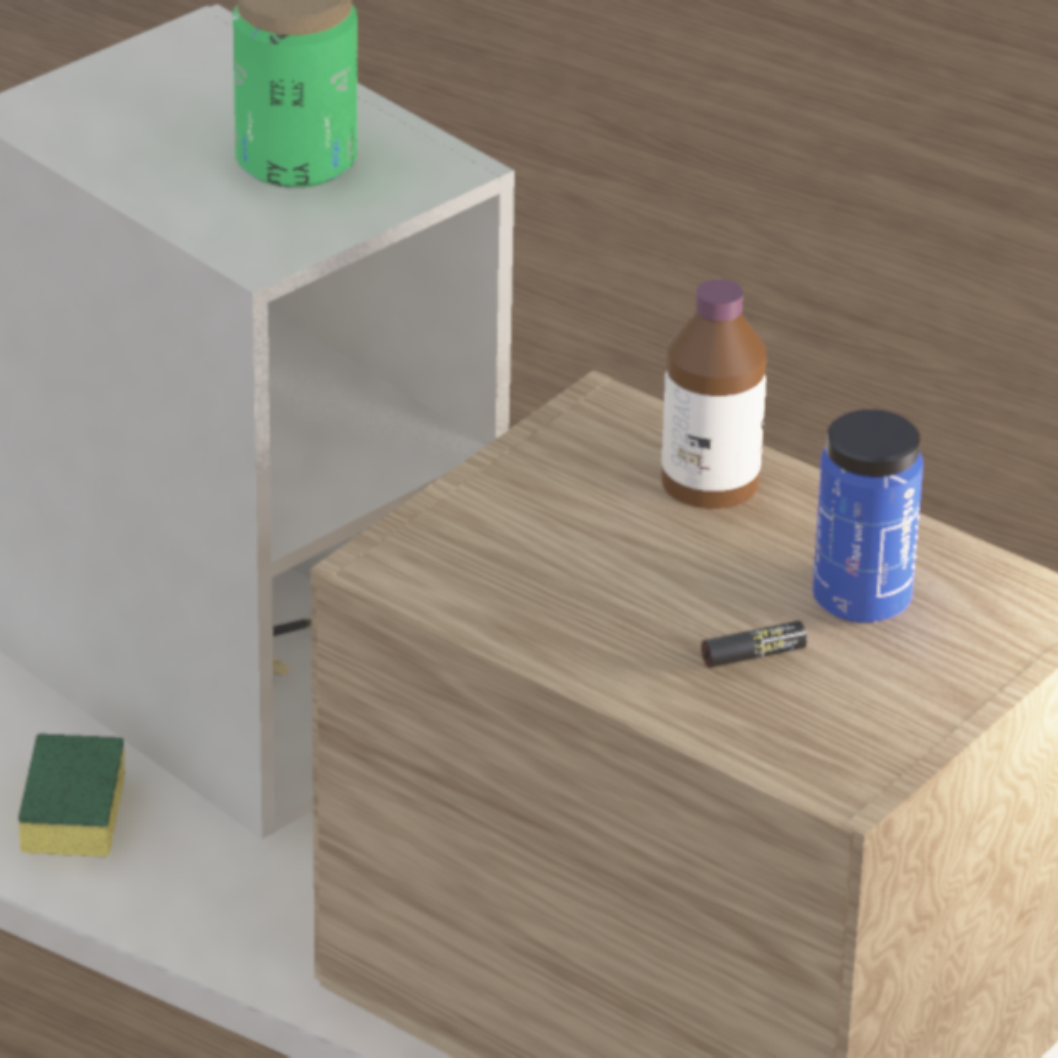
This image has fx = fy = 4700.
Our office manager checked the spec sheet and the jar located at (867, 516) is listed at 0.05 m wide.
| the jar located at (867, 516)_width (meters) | 0.05 |
